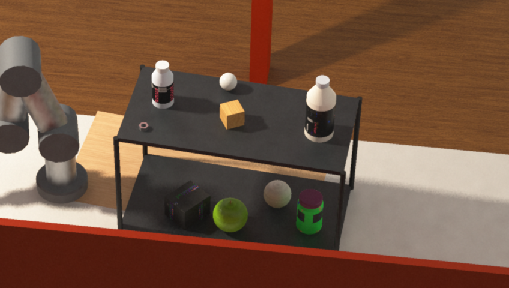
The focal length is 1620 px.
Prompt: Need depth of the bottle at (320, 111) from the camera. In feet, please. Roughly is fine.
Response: 12

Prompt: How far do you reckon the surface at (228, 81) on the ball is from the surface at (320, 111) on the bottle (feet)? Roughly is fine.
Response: 1

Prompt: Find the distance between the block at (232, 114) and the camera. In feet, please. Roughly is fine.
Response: 12

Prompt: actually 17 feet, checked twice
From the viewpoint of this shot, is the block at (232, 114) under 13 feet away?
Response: no

